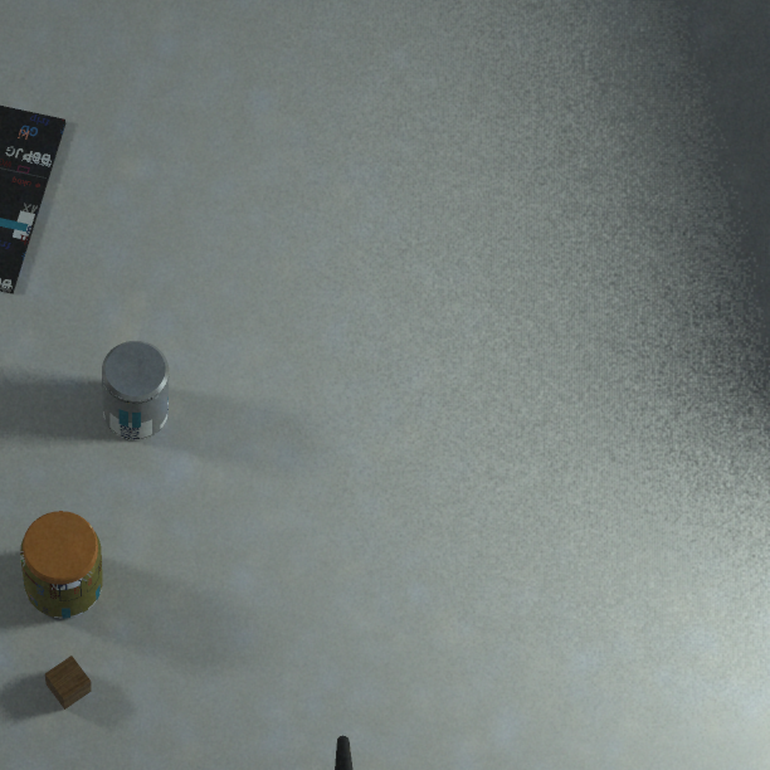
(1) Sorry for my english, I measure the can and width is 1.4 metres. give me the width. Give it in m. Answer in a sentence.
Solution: About 0.07 metres, going by the photo. Is 1.4 metres a typo?
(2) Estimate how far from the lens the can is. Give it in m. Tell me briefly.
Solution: Depth: 2.51 metres.
